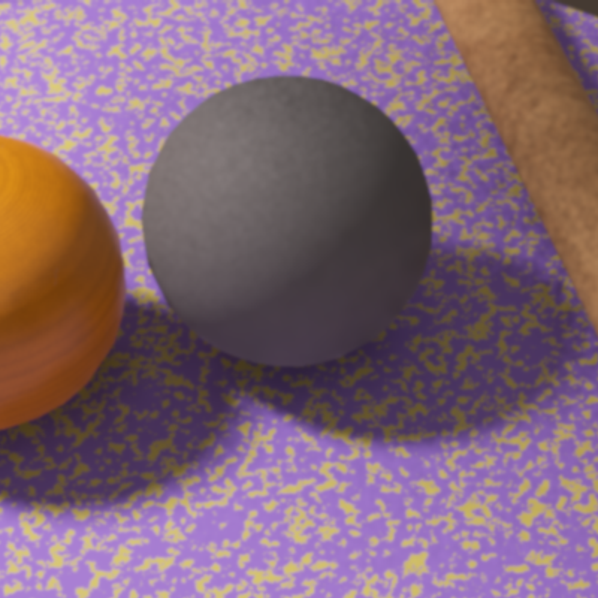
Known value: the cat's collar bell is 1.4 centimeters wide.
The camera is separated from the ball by 44.7 centimeters.
